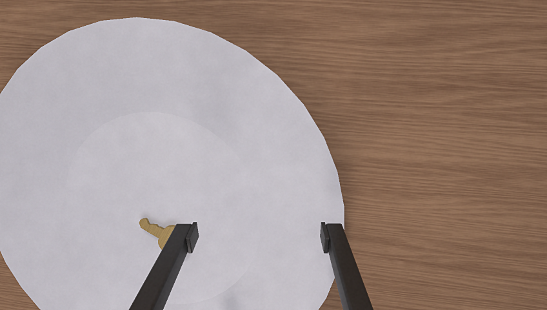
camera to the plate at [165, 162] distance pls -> The plate at [165, 162] has a depth from the camera of 18.3 centimetres.
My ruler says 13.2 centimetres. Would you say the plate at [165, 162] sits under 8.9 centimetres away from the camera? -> no
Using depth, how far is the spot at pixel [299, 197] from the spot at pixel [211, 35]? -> The 3D distance between the spot at pixel [299, 197] and the spot at pixel [211, 35] comes to 8.1 centimetres.
